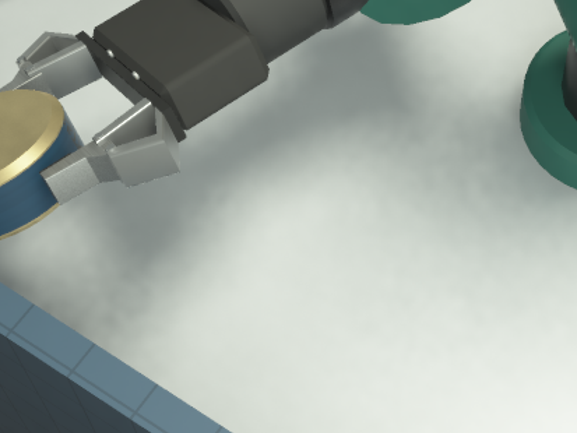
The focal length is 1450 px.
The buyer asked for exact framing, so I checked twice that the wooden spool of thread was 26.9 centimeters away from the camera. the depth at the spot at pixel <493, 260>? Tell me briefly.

The camera is separated from the spot at pixel <493, 260> by 83.6 centimeters.

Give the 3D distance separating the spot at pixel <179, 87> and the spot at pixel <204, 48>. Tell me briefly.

Straight-line distance, the spot at pixel <179, 87> to the spot at pixel <204, 48>: 2.7 centimeters.

